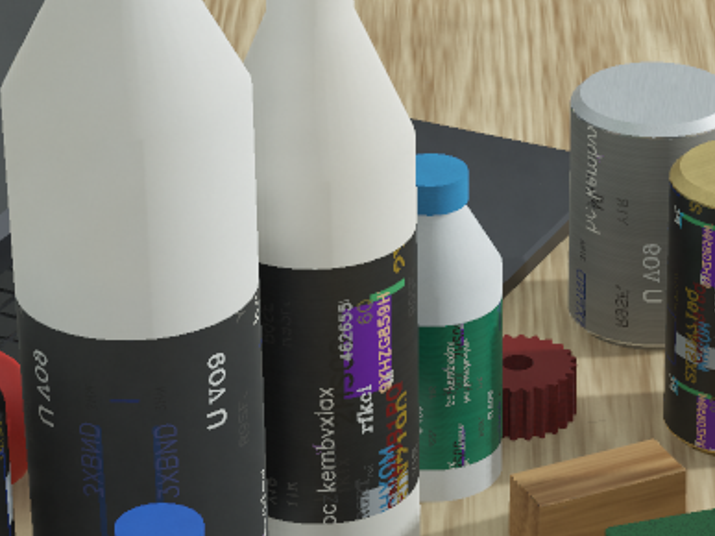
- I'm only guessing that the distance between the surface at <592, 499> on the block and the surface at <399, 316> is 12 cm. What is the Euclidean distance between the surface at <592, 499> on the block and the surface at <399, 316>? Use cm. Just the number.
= 12.3
